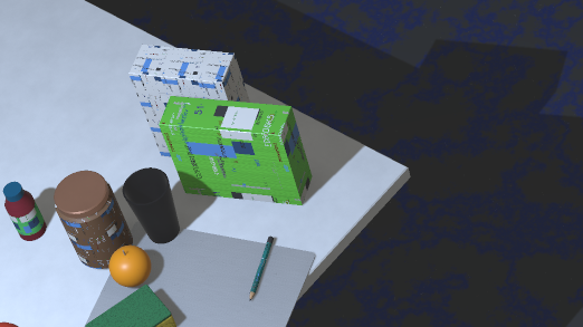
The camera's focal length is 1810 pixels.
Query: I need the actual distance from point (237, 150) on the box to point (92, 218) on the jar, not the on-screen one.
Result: 0.8 feet
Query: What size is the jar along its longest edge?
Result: 0.5 feet
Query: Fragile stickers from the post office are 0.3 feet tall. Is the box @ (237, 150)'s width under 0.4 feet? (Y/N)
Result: N
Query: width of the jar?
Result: 0.3 feet
